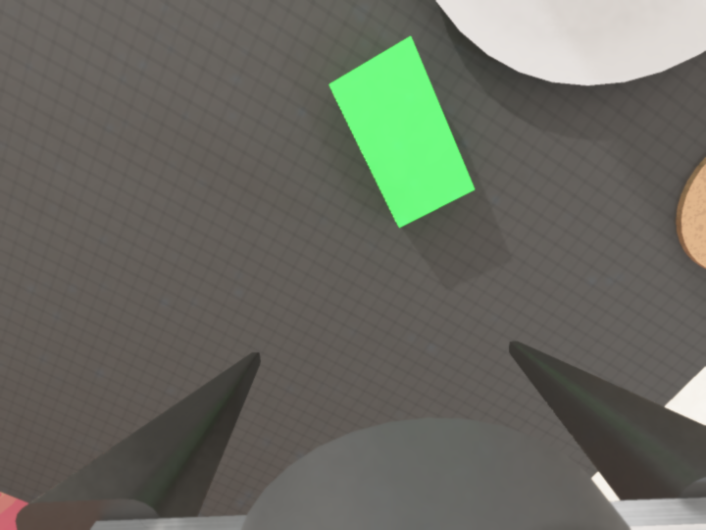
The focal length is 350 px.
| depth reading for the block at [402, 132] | 18.6 cm |
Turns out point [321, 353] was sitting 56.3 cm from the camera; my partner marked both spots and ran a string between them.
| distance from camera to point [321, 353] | 56.3 cm |
